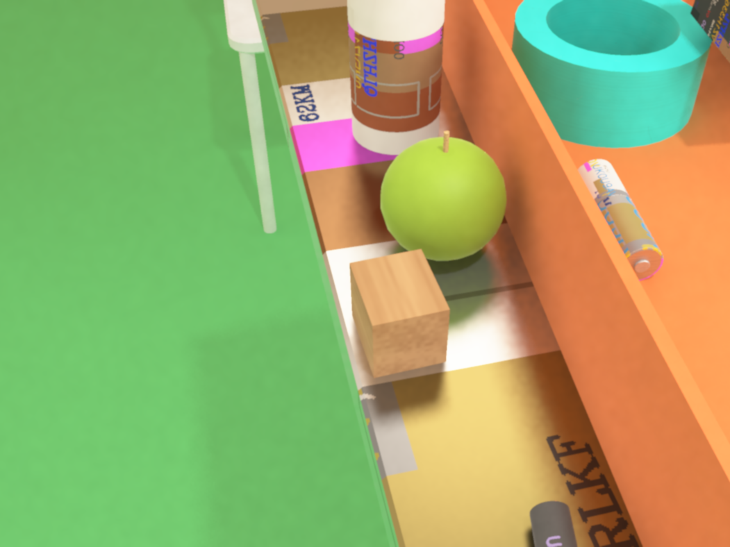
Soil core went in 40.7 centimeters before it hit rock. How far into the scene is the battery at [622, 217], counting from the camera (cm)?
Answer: About 38.6 centimeters
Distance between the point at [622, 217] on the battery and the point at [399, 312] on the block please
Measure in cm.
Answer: About 12.8 centimeters
